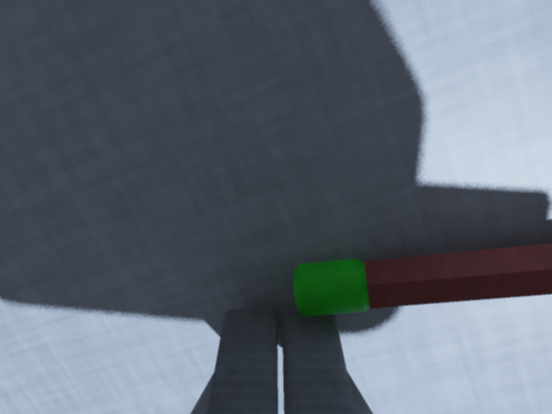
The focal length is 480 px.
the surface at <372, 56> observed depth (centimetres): 7.7
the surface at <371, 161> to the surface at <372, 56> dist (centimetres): 1.8
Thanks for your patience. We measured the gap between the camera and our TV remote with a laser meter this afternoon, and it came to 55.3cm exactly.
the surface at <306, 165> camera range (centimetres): 8.6
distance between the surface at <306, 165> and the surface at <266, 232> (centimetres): 1.5
